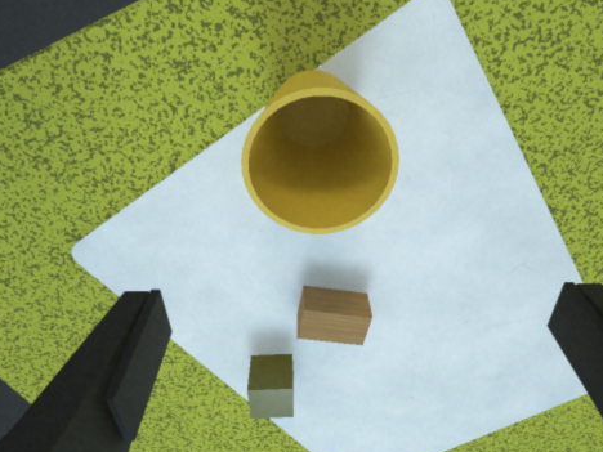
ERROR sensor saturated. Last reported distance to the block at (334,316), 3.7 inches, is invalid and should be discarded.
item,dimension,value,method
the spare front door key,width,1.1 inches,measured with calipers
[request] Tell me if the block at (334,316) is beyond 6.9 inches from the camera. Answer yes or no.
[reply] yes
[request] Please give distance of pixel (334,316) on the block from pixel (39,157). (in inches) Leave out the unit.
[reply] 8.3
